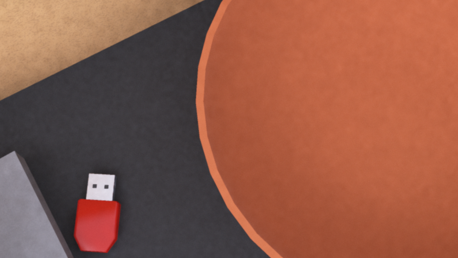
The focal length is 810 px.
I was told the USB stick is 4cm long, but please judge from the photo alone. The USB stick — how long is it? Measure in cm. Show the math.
Depth ≈ 35.9 cm
Endpoints: (93, 251), (102, 174)
Apparent span = √((102 - 93)² + (251 - 174)²) = 78 px
Real span = depth × apparent span / focal length = 35.9 × 78 / 810 = 3.5 cm
